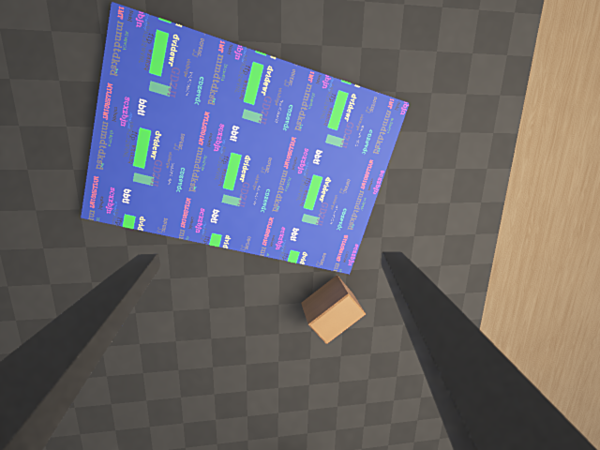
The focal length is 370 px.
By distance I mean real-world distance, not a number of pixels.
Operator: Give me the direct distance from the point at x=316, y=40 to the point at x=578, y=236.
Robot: 127.4 cm.
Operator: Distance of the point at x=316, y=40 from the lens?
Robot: 29.9 cm.
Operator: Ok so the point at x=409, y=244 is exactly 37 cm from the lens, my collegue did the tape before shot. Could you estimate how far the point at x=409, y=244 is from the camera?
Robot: 37 cm.
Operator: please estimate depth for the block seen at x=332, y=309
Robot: 33 cm.
